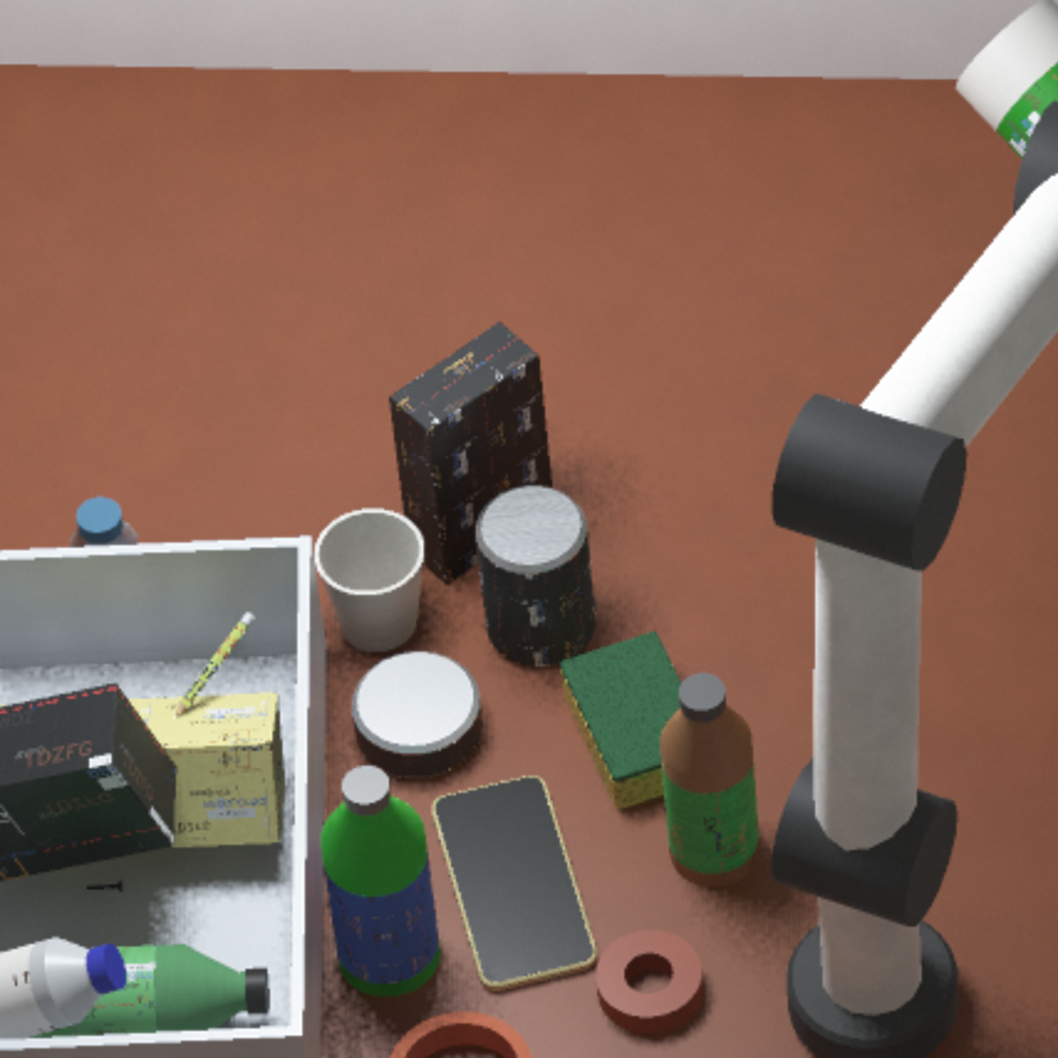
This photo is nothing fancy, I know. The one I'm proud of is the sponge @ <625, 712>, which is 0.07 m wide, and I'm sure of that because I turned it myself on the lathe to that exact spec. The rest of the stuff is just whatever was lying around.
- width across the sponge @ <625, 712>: 0.07 m
